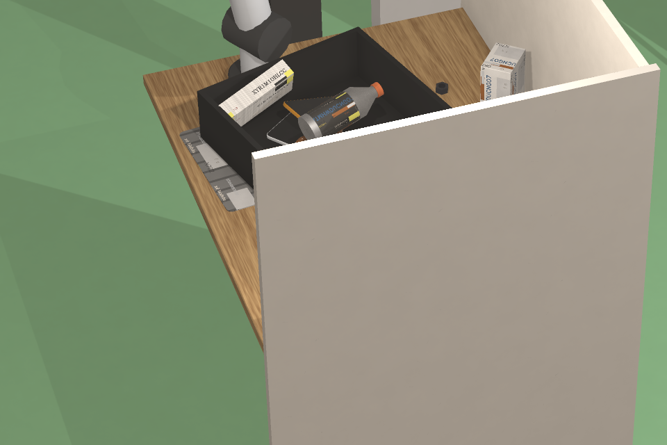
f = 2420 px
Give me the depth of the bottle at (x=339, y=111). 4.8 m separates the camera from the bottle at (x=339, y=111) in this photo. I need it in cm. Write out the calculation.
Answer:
Distance from the camera = 480.0 cm (your figure)
There's nothing to calculate: the depth is 480.0 cm.
